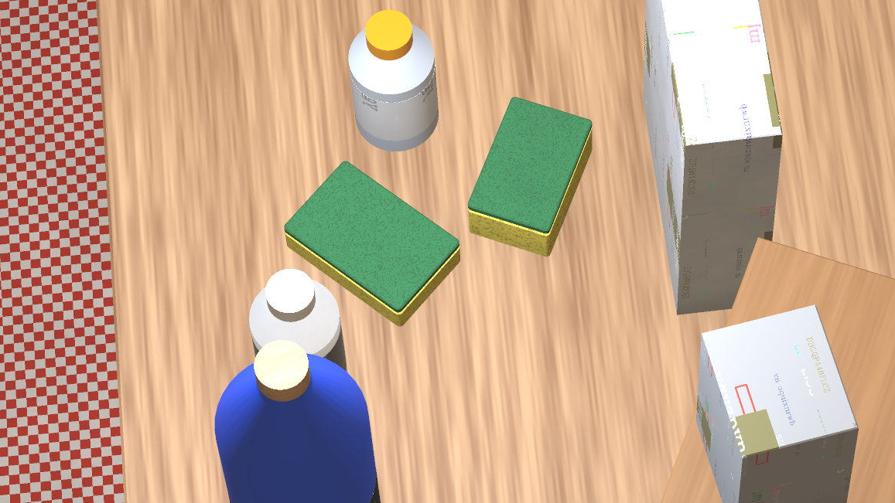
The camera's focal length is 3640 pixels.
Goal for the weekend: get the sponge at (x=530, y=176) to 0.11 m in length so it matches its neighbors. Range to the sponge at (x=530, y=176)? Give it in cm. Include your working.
Actual size ~ 9.4 cm
Edge pixels: (503, 243), (556, 109)
Apparent size = sqrt((556 - 503)**2 + (243 - 109)**2) = 144 px
Depth = focal length * actual size / apparent size = 3640 * 9.4 / 144 = 237.6 cm
